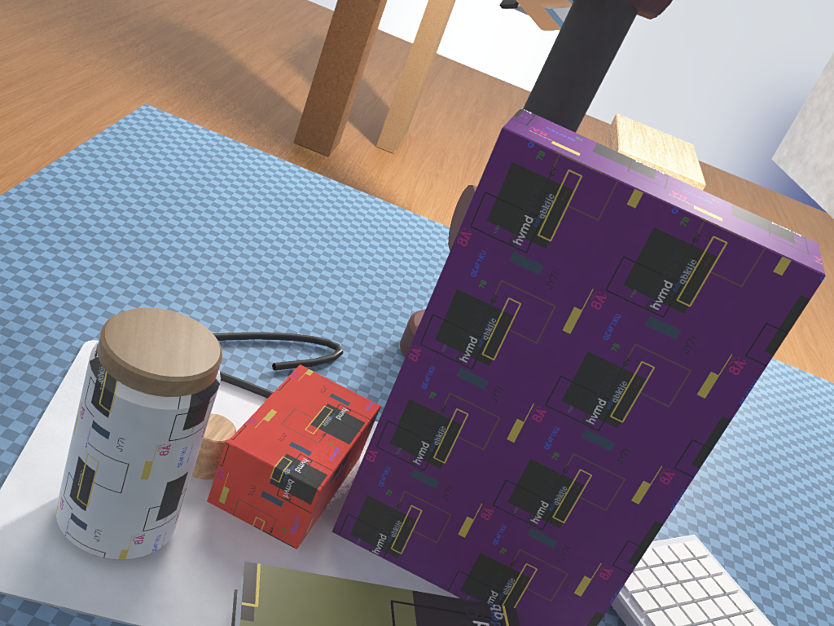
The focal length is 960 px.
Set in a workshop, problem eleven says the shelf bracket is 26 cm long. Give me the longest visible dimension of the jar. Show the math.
Distance from the camera: about 59.3 cm
Edge pixels: (99, 555), (172, 311)
Size in pixels = sqrt((172 - 99)^2 + (555 - 311)^2) = 255 px
Physical size = distance from the camera * size in pixels / focal length = 59.3 * 255 / 960 = 15.8 cm
